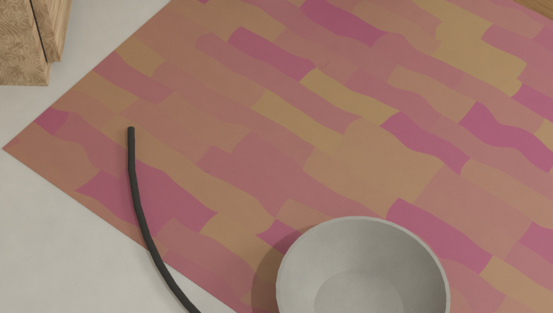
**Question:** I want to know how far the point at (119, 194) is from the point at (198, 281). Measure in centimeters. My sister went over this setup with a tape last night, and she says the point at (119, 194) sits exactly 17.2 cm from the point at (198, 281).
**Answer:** 17.2 cm

